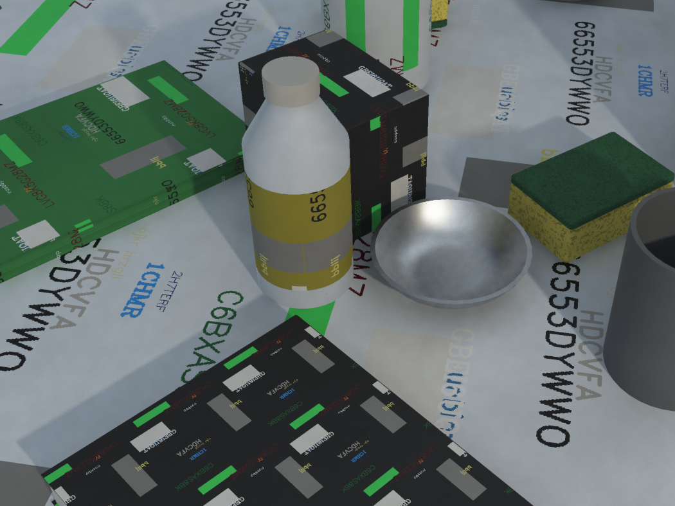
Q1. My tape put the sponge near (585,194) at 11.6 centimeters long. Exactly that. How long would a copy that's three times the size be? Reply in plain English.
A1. Going by the figure you gave, it's 34.8 centimeters.

